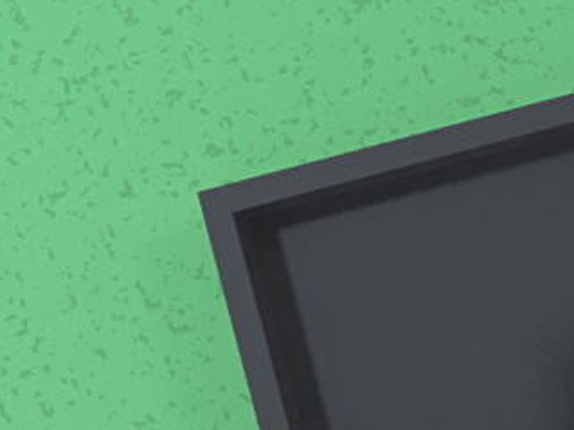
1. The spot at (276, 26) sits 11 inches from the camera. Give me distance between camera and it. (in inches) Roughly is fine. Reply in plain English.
The spot at (276, 26) sits 11 inches from the camera.
